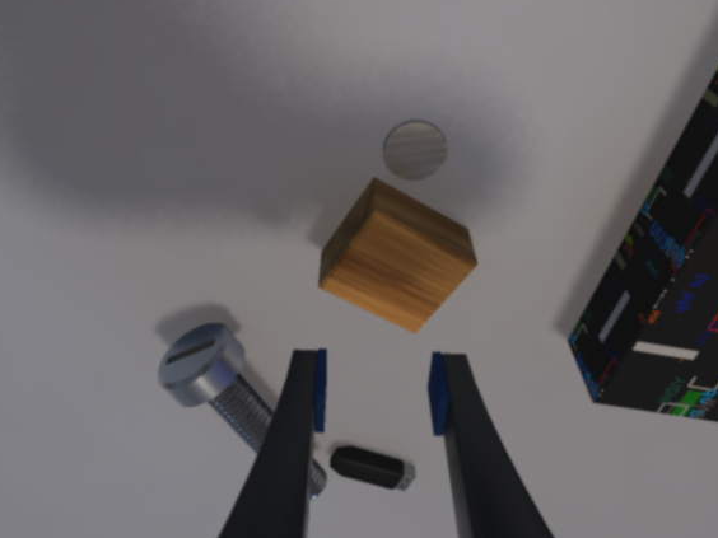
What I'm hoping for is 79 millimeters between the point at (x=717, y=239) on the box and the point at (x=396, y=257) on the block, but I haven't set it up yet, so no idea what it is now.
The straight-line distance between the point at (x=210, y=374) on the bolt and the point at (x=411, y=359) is 78 millimeters.
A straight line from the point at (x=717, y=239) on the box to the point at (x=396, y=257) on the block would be 87 millimeters long.
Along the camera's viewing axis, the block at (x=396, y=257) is 180 millimeters out.
